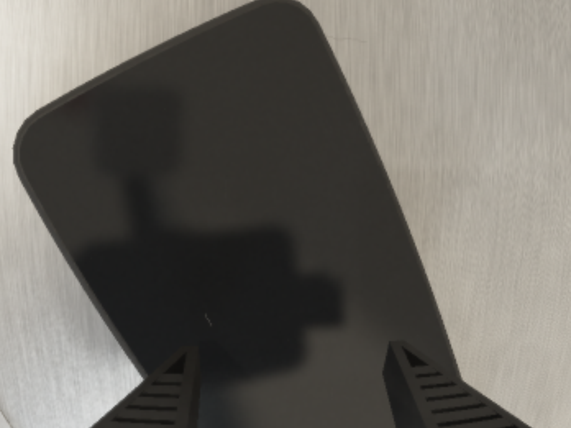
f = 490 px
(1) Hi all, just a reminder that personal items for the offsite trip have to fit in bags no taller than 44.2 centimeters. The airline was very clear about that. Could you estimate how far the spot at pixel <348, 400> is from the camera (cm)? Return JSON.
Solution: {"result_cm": 12}
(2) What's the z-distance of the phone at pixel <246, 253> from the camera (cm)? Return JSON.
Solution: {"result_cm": 10.6}
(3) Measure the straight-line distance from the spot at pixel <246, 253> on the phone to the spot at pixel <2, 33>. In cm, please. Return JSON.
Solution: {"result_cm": 7.4}
